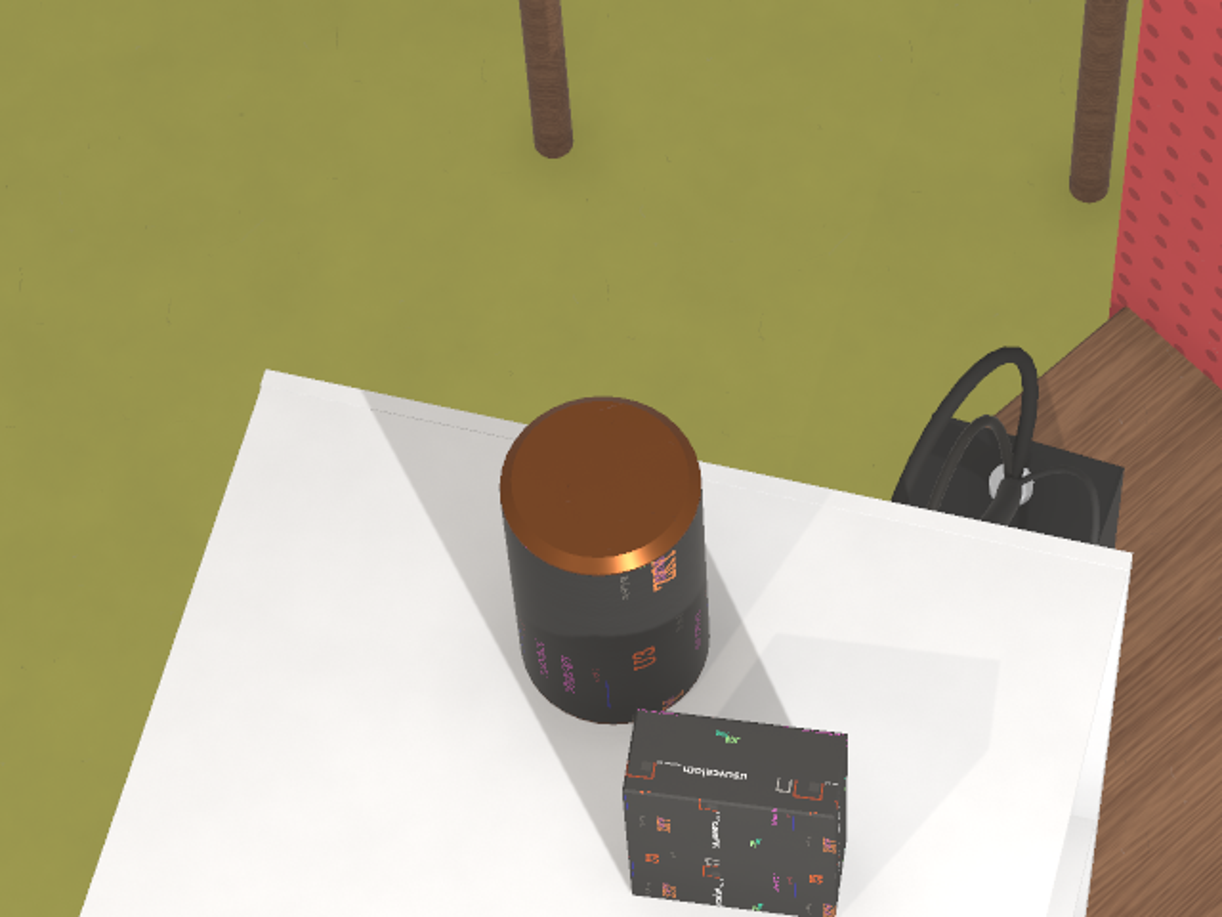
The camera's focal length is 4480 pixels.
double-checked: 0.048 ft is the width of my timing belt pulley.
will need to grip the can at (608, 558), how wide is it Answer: 0.2 ft.
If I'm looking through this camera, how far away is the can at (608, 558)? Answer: 4.7 ft.
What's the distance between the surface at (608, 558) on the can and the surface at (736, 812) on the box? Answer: 0.3 ft.
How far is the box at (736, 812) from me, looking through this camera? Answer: 4.7 ft.
